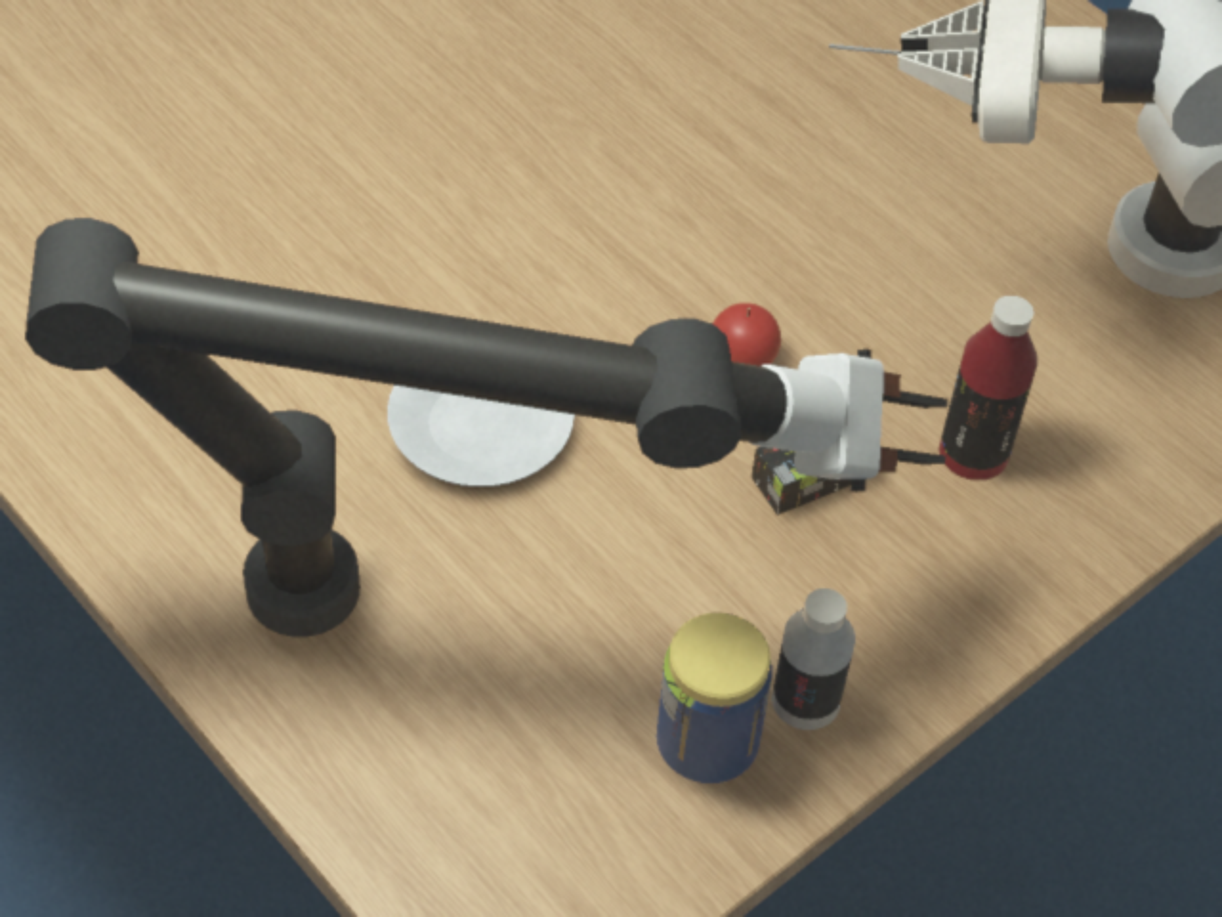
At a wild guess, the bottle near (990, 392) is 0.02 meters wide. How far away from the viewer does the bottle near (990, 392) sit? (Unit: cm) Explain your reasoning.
Real size: about 5.5 cm
Endpoints: (957, 378), (1025, 397)
Apparent size = sqrt((1025 - 957)^2 + (397 - 378)^2) = 71 px
Focal length: about 2180 px
Depth = focal length * real size / apparent size = 2180 * 5.5 / 71 = 168.9 cm
